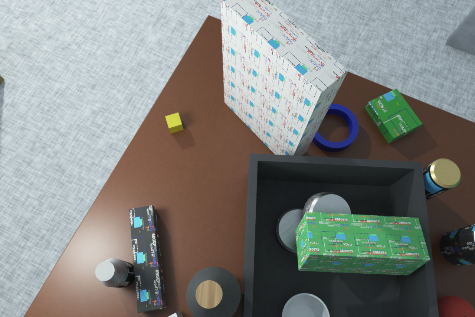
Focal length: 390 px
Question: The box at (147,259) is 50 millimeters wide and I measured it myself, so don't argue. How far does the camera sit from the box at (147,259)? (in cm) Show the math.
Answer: Physical size ≈ 5.0 cm (as stated)
Opposite edges: (133, 260), (160, 257)
Size in pixels = √((160 - 133)² + (260 - 257)²) = 27 px
Distance from the camera = focal length · physical size / size in pixels = 390 · 5.0 / 27 = 72.2 cm
